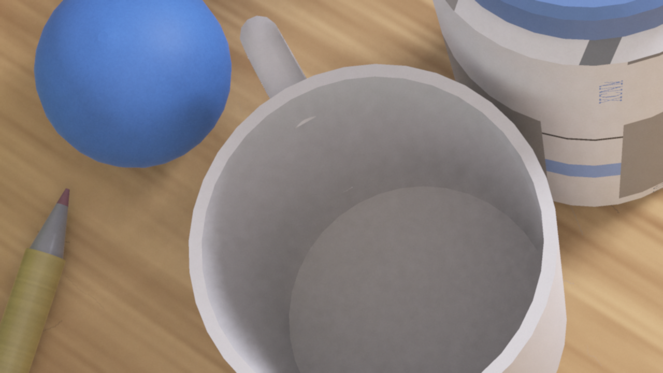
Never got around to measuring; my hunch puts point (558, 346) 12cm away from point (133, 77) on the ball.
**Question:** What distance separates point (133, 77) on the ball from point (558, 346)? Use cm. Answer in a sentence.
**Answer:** The segment joining point (133, 77) on the ball and point (558, 346) has a length of 13cm.

